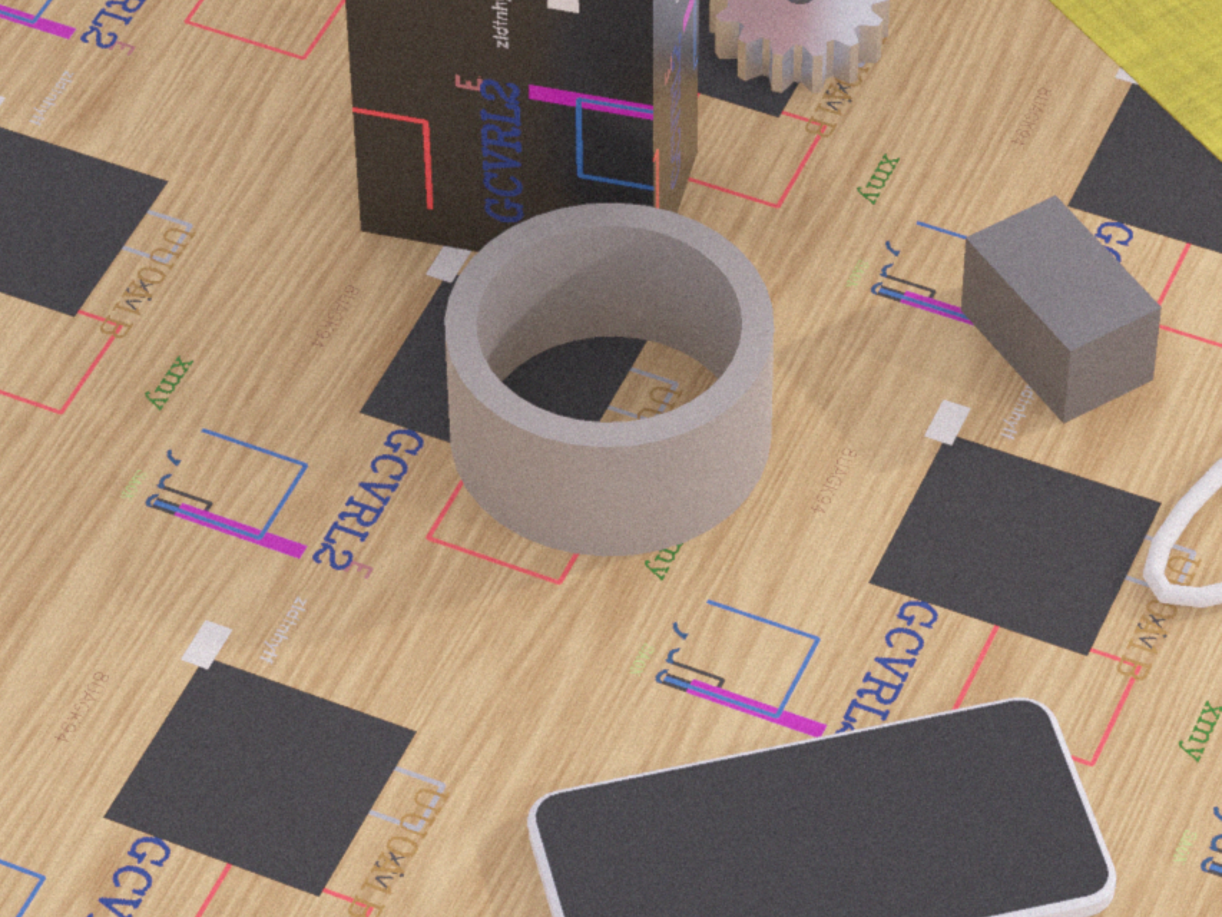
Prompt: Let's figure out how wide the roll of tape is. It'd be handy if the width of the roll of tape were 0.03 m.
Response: 0.09 m

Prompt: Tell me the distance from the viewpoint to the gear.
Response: 1.53 m

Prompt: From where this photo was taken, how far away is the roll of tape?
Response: 1.45 m

